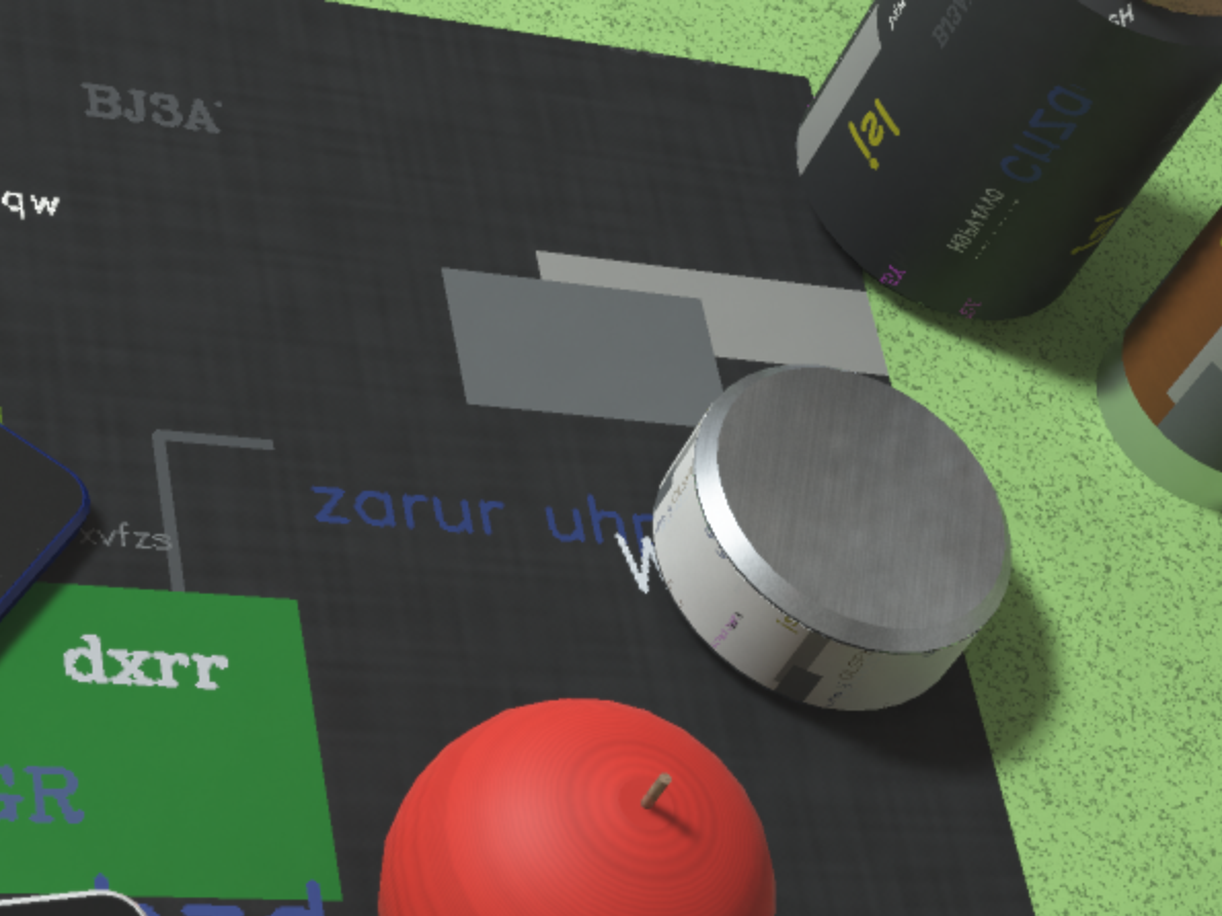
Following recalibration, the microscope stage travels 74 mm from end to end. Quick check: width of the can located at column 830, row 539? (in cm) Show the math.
Distance from the camera ≈ 75.6 cm
Edge pixels: (694, 429), (965, 646)
Span in the image = √((965 - 694)² + (646 - 429)²) = 347 px
Focal length ≈ 3160 px
True span = distance from the camera · span in the image / focal length = 75.6 · 347 / 3160 = 8.3 cm
